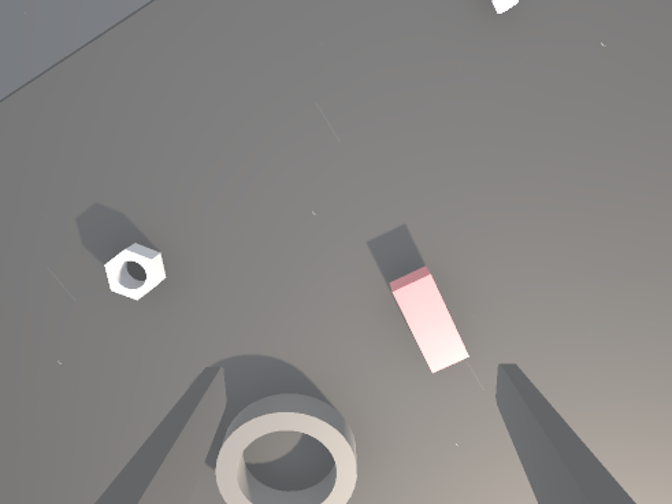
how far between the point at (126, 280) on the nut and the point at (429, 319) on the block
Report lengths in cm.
21.6 cm

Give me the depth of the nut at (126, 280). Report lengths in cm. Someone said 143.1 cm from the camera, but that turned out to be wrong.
33.7 cm

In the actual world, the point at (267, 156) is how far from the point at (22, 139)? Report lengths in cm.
16.2 cm

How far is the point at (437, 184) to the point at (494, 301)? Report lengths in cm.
10.1 cm

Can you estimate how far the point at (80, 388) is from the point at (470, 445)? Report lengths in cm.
31.1 cm

